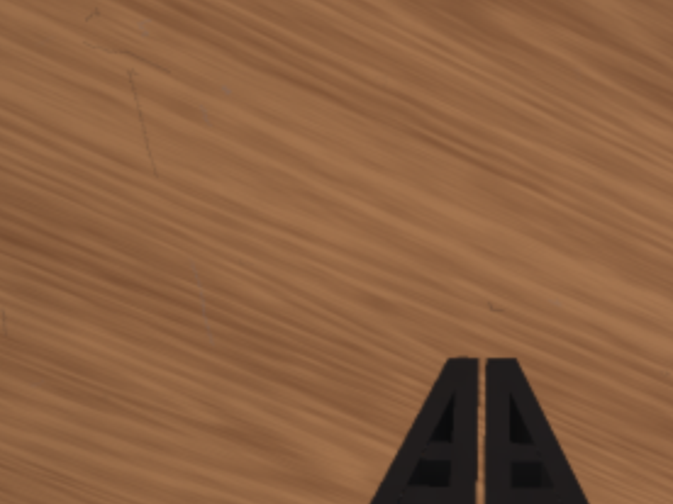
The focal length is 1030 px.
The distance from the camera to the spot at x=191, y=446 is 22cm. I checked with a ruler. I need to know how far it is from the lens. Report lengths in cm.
I'll go with the given 22 centimeters.
